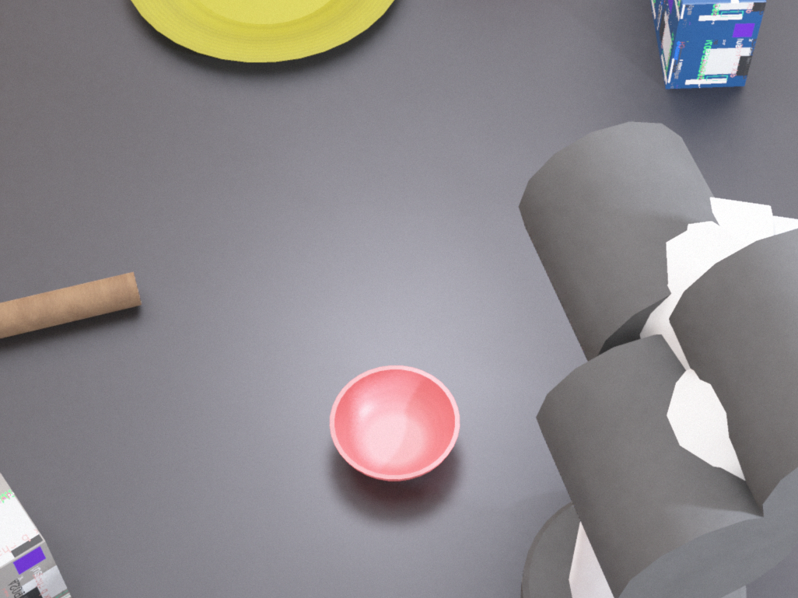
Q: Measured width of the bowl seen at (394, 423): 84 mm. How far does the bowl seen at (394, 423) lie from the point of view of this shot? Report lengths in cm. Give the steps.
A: Actual size ≈ 8.4 cm (given)
Endpoints: (352, 465), (437, 380)
Size in pixels = sqrt((437 - 352)^2 + (465 - 380)^2) = 120 px
Focal length ≈ 1620 px
Depth = focal length * actual size / size in pixels = 1620 * 8.4 / 120 = 113.4 cm
